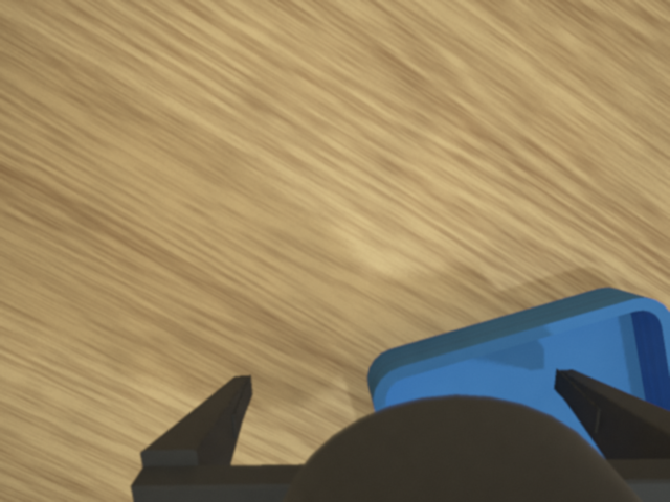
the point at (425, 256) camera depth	12 centimeters
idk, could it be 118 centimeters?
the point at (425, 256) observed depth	12 centimeters
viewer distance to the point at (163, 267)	12 centimeters
